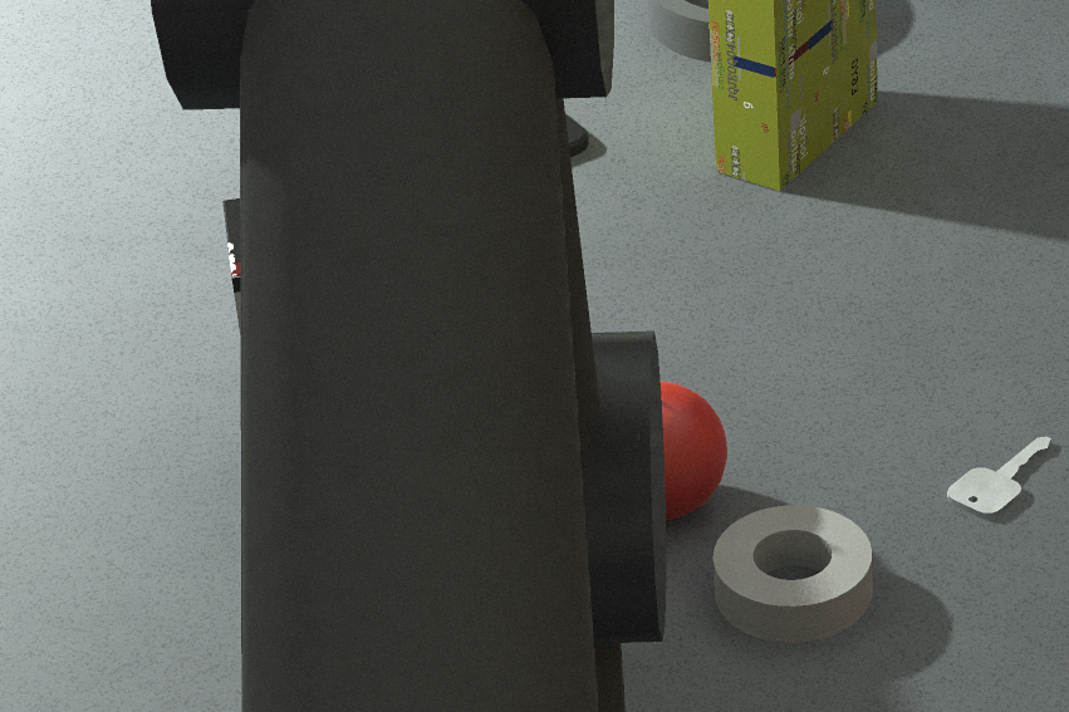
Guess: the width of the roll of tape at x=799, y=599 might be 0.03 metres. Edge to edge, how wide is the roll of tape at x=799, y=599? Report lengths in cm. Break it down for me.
Distance from the camera ≈ 131.4 cm
Endpoints: (714, 573), (872, 573)
Size in the image = 872 − 714 = 158 px
Focal length ≈ 3270 px
Actual size = distance from the camera × size in the image ÷ focal length = 131.4 × 158 ÷ 3270 = 6.3 cm
